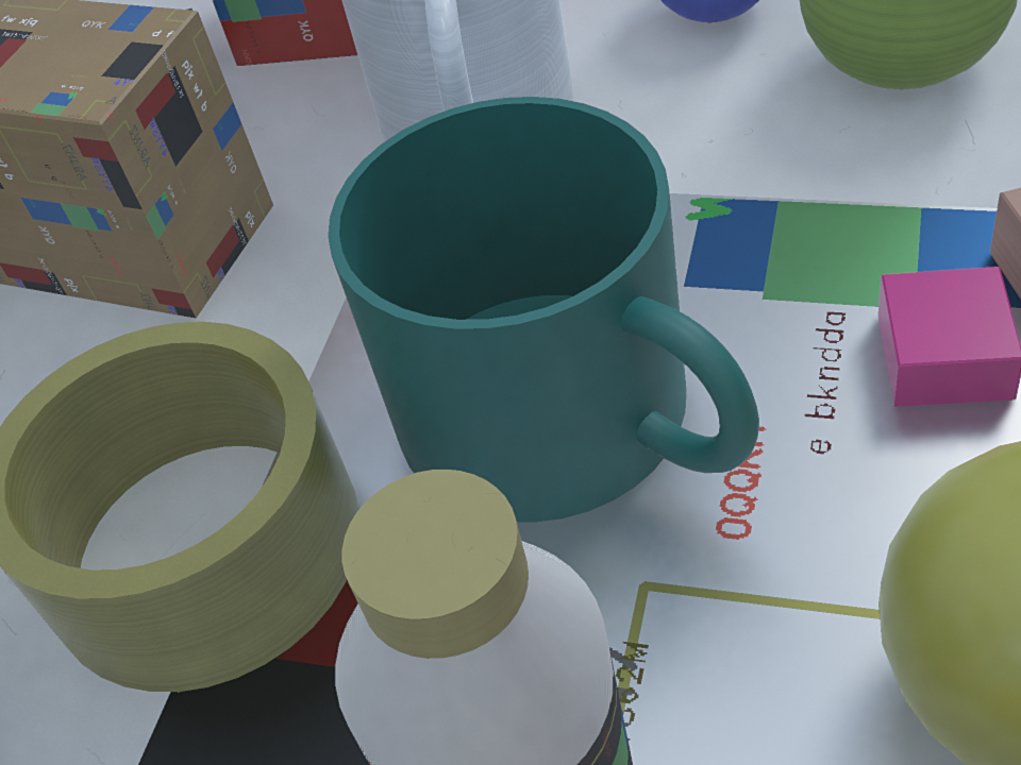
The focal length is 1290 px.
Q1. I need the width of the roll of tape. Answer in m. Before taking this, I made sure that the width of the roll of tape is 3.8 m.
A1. About 0.086 m, going by the photo. Is 3.8 m a typo?

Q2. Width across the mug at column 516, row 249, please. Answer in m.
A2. 0.085 m

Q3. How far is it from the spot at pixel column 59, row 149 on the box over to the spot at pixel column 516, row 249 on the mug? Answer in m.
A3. 0.144 m

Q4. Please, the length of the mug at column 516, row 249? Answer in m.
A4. 0.12 m

